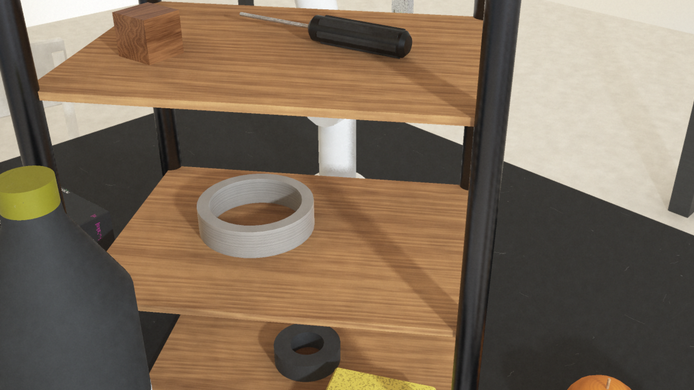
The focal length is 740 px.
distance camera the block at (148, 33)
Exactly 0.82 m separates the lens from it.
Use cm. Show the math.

Distance from the camera ≈ 82.0 cm (your figure)
There's nothing to calculate: the depth is 82.0 cm.
